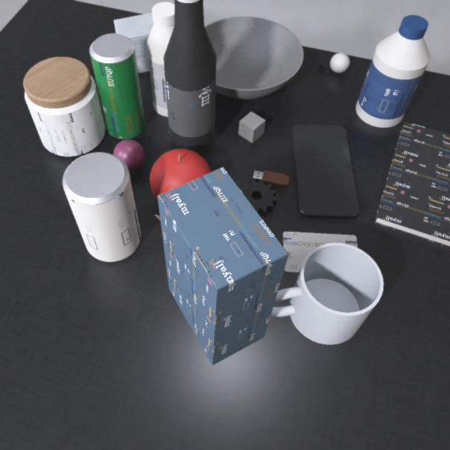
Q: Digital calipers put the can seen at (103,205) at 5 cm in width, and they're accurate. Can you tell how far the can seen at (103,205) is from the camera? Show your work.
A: Real span = 5.0 cm, as given
Edges: (75, 216), (133, 197)
Span in the image = √((133 − 75)² + (216 − 197)²) = 61 px
Focal length ≈ 490 px
Depth = focal length × real span ÷ span in the image = 490 × 5.0 ÷ 61 = 40.2 cm
